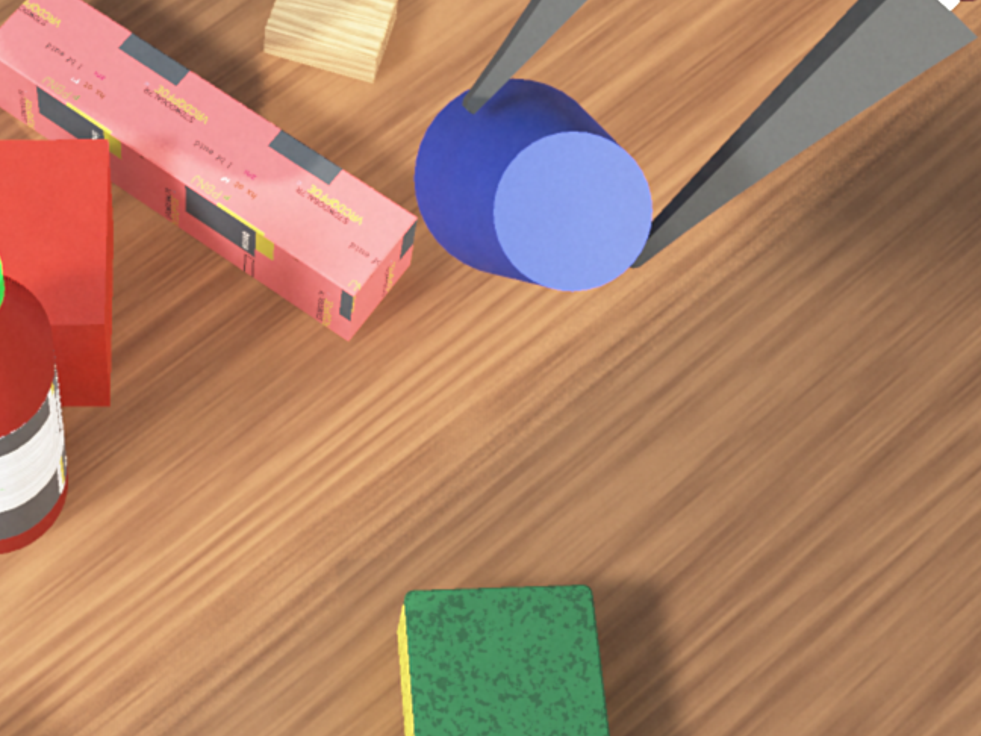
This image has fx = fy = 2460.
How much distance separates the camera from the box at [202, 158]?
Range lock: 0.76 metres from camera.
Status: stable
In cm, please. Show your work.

Depth = 76.0 cm (as stated)
So the depth is 76.0 cm.
